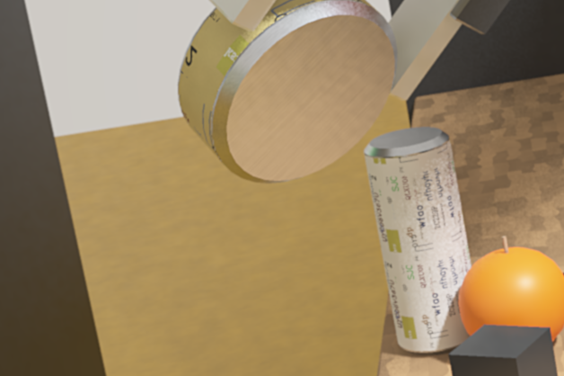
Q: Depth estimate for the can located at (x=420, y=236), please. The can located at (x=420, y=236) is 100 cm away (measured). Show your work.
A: Depth: about 100.0 cm, as given
There's nothing to calculate: the depth is 100.0 cm.
